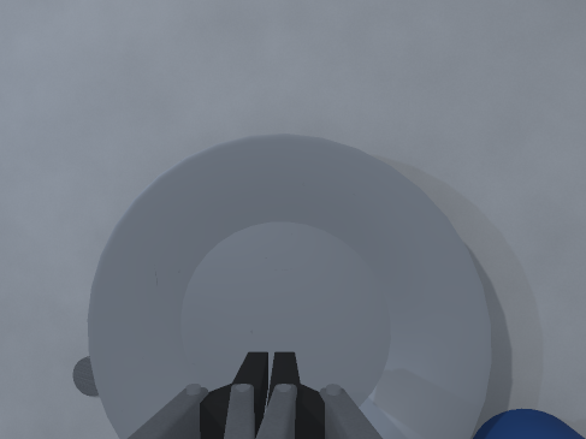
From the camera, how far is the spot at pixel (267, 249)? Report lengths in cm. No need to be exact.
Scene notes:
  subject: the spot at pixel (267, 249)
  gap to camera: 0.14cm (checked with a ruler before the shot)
That 0.14cm doesn't fit this picture. I'd estimate 21cm.

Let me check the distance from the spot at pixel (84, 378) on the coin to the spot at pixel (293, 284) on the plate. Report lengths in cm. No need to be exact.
13cm

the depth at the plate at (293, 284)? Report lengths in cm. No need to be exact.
21cm

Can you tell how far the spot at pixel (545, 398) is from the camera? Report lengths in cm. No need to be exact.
19cm

